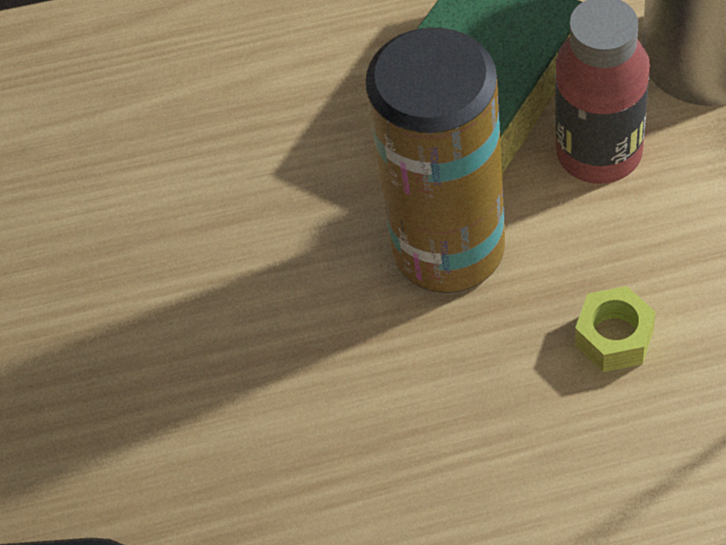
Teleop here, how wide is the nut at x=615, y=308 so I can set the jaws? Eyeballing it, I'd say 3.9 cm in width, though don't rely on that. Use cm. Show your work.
Distance from the camera ≈ 74.5 cm
Endpoints: (580, 317), (649, 340)
Span in the image = √((649 - 580)² + (340 - 317)²) = 73 px
Focal length ≈ 1670 px
Real span = distance from the camera × span in the image / focal length = 74.5 × 73 / 1670 = 3.3 cm
